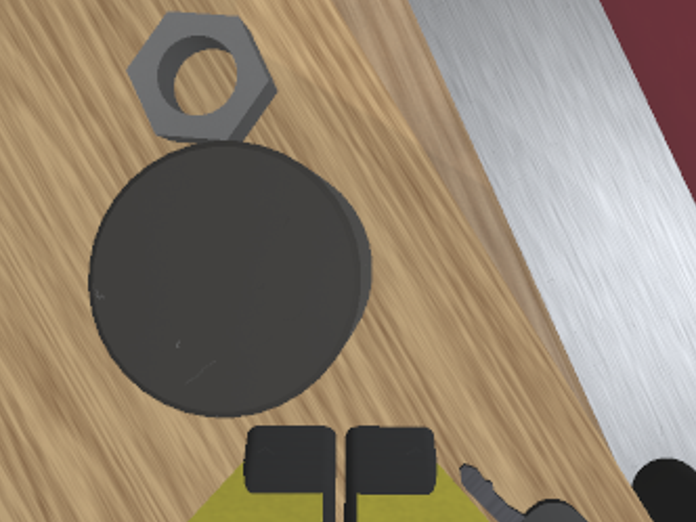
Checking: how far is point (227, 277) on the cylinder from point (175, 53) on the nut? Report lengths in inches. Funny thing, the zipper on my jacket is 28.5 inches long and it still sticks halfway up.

3 inches

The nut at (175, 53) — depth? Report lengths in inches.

9.4 inches

